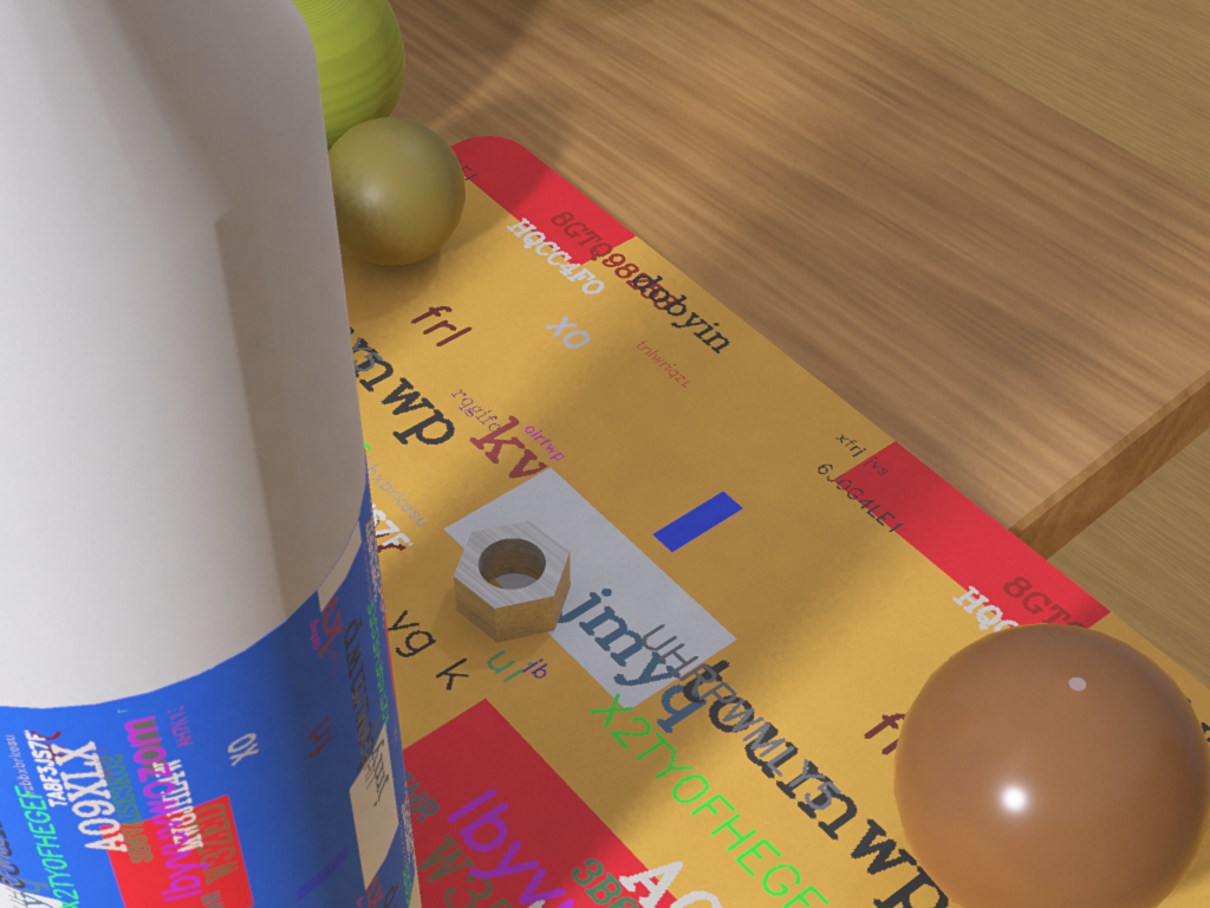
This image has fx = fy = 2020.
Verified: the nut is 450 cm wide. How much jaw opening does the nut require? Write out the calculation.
450 cm can't be right, so I'll go by the picture.
Depth: about 49.8 cm
Edge pixels: (455, 593), (570, 569)
Apparent size = sqrt((570 - 455)^2 + (593 - 569)^2) = 117 px
Real size = depth * apparent size / focal length = 49.8 * 117 / 2020 = 2.9 cm
